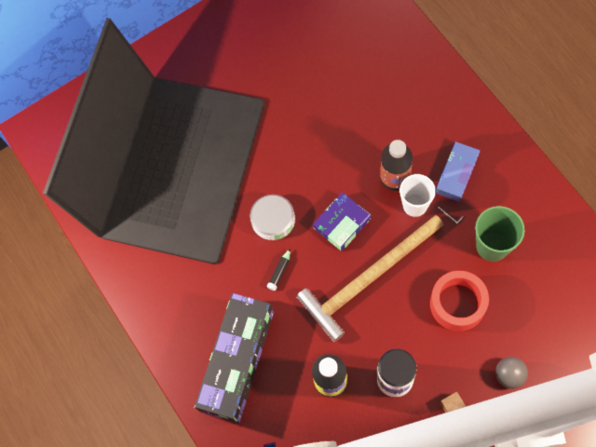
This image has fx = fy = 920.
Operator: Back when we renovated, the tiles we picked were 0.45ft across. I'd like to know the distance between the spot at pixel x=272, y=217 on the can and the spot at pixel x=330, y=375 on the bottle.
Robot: The 3D distance between the spot at pixel x=272, y=217 on the can and the spot at pixel x=330, y=375 on the bottle comes to 1.2ft.
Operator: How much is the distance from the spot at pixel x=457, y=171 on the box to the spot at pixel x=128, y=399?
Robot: A string stretched from the spot at pixel x=457, y=171 on the box to the spot at pixel x=128, y=399 would measure 4.3ft.
